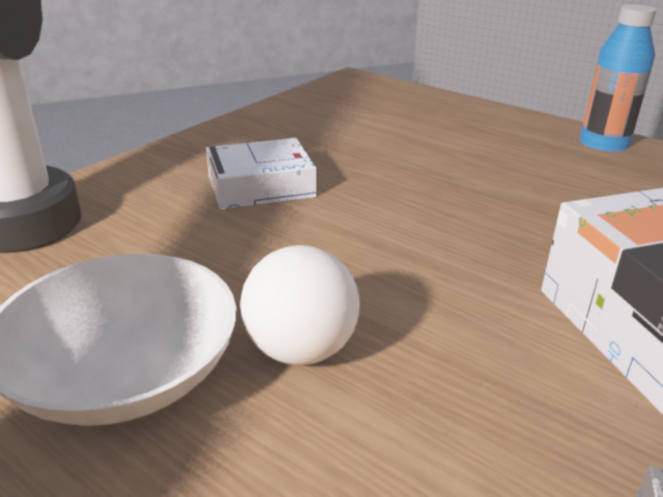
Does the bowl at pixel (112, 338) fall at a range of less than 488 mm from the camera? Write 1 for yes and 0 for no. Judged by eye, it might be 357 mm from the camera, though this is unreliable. 1
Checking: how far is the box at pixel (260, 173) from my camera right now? about 518 mm
